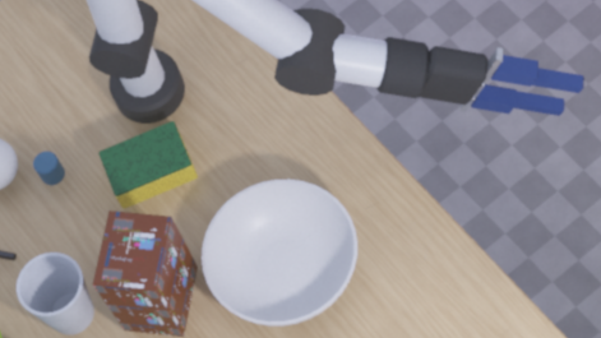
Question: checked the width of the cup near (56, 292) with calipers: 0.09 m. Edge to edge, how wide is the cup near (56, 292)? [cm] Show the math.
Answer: Physical span = 9.0 cm (your figure)
So the width is 9.0 cm.
